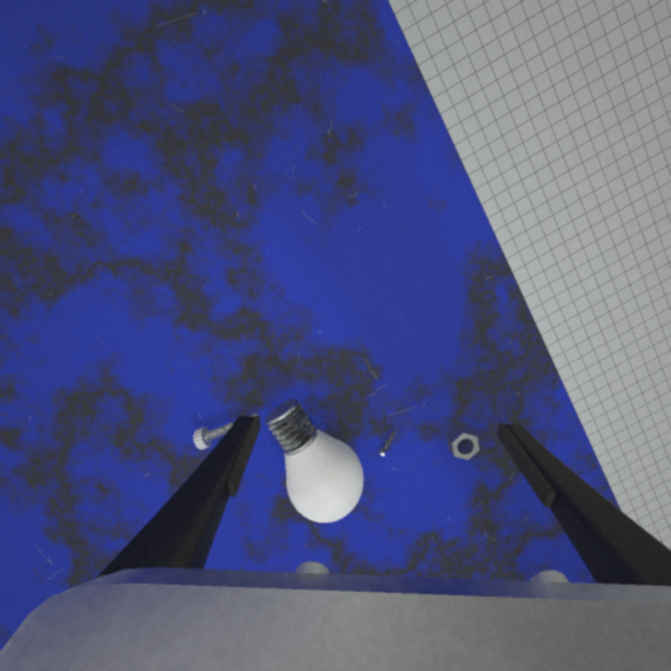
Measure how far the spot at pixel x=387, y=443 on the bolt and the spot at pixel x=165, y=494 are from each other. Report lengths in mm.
173mm
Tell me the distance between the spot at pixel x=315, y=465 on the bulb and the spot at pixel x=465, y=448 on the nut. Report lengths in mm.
122mm
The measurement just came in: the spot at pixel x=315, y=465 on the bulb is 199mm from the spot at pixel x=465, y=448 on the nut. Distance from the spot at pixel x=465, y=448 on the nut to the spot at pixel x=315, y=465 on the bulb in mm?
199mm
